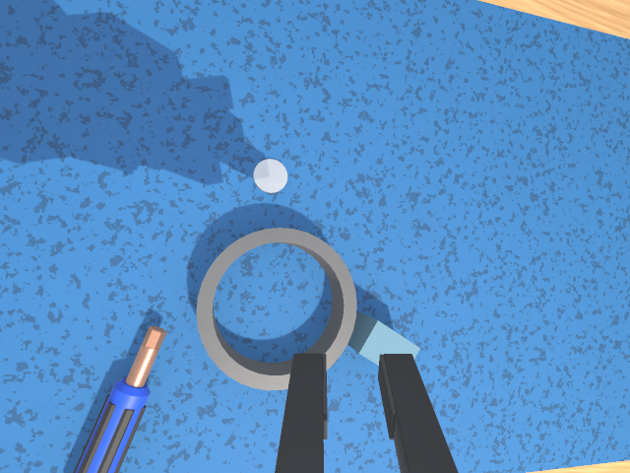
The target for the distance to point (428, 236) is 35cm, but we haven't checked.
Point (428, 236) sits 26cm from the camera.
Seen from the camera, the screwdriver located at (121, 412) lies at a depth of 19cm.
